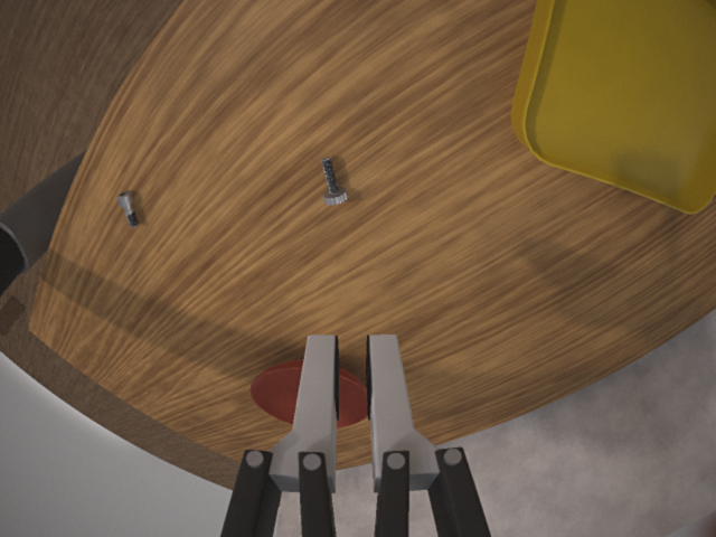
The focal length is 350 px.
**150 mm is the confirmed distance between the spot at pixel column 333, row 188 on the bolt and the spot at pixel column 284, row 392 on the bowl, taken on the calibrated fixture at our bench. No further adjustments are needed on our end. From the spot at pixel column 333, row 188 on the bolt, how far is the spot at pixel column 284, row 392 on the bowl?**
150 mm

